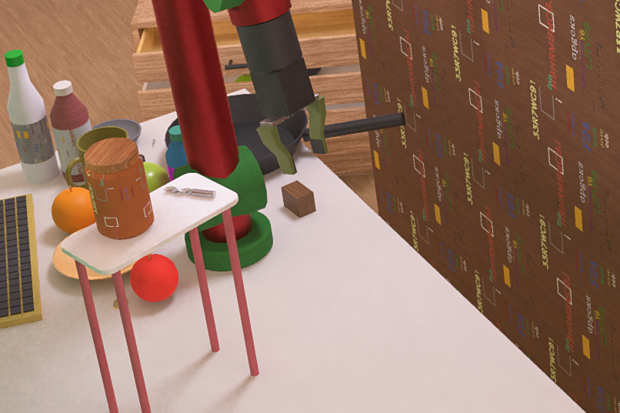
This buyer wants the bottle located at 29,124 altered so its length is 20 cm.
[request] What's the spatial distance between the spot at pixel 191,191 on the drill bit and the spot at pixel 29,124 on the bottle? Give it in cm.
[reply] 67 cm
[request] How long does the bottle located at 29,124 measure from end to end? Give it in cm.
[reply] 24 cm
